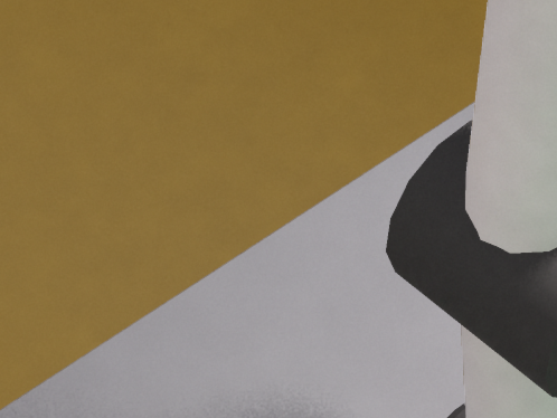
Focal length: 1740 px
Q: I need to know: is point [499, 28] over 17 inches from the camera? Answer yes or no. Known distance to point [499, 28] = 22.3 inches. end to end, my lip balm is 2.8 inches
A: Yes.
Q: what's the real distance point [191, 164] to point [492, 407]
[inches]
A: It comes to 64.7 inches.
